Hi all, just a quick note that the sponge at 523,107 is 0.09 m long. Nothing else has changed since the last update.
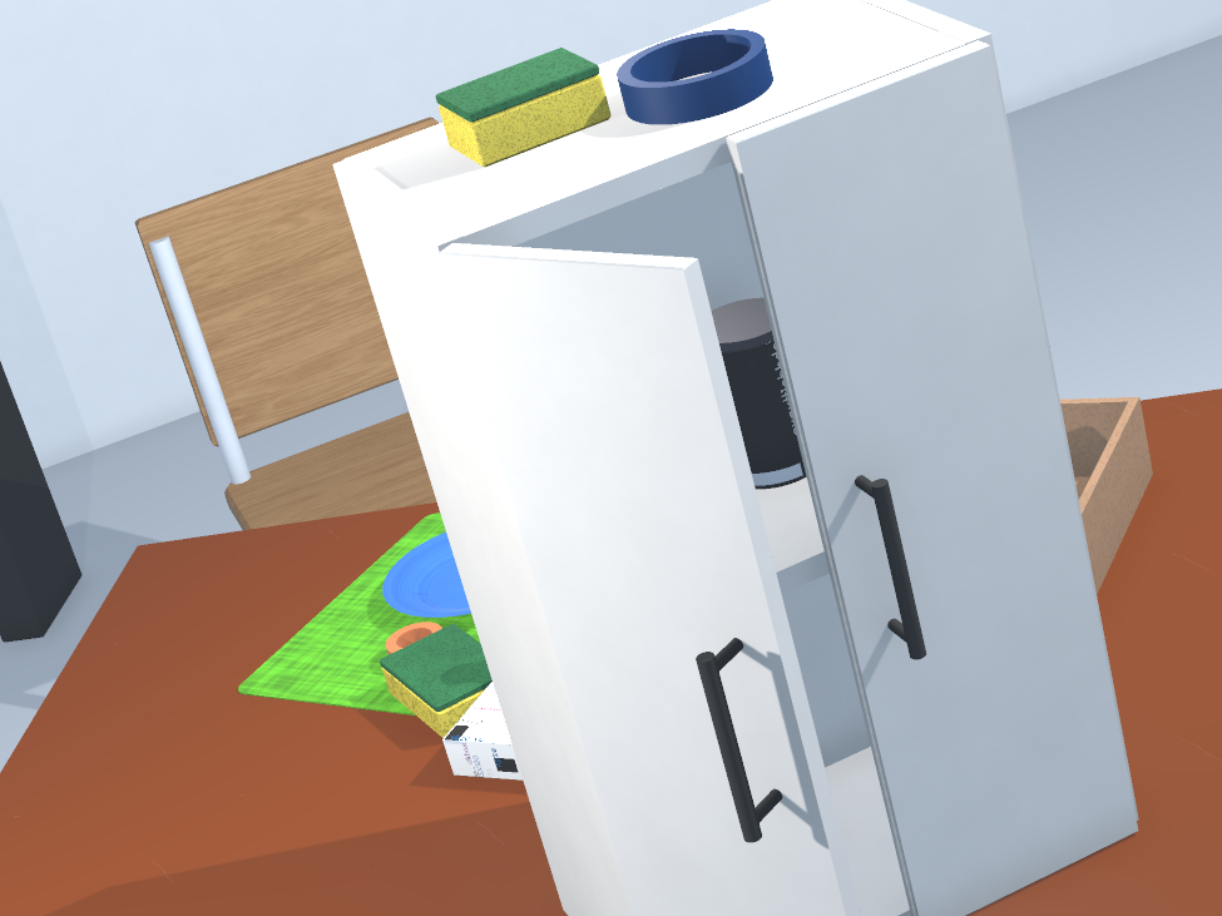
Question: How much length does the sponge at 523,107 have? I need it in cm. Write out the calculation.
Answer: Actual size ~ 9.0 cm (given)
There's nothing to calculate: the length is 9.0 cm.
